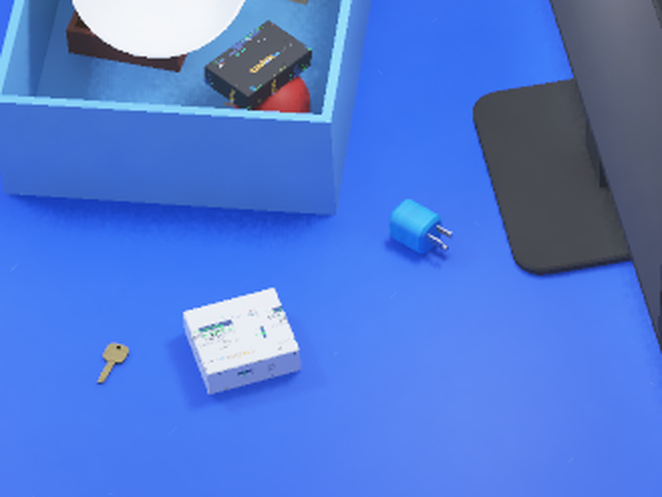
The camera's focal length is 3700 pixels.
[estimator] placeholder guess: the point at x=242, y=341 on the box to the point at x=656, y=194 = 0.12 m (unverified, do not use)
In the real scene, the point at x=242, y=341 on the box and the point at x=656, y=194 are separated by 0.41 m, point to point.
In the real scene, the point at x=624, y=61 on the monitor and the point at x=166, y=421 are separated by 0.5 m, point to point.
